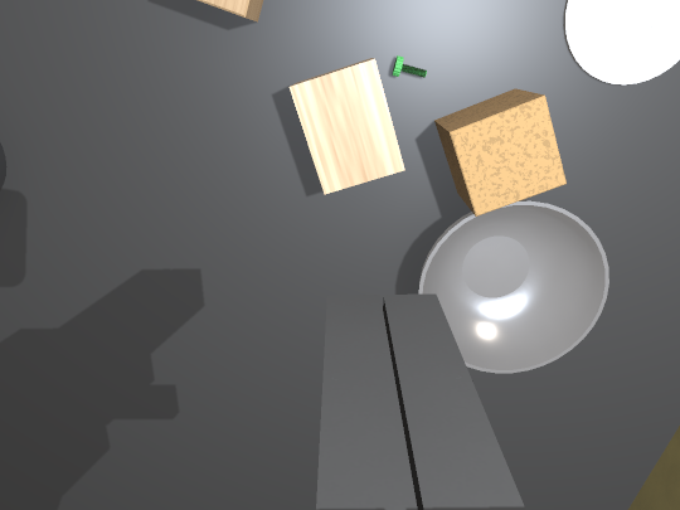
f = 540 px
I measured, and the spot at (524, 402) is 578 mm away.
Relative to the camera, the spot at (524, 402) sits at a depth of 578 mm.
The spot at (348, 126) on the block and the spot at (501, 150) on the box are 119 mm apart.
